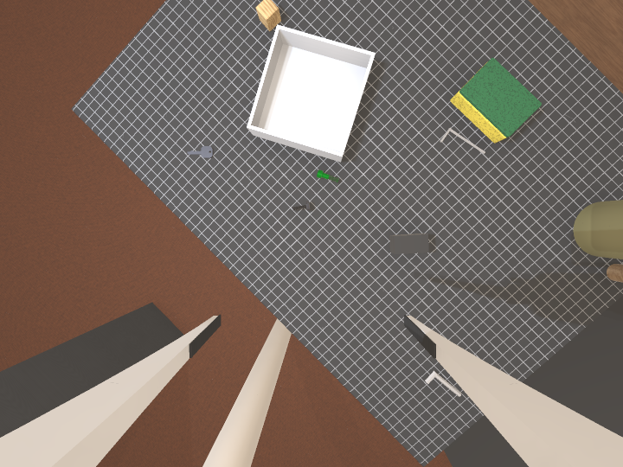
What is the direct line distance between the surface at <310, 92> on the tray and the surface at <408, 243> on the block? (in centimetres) 28 centimeters
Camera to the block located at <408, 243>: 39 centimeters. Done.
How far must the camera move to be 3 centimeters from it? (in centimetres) 36 centimeters
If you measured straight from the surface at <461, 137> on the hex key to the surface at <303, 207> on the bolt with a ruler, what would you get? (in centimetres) 28 centimeters
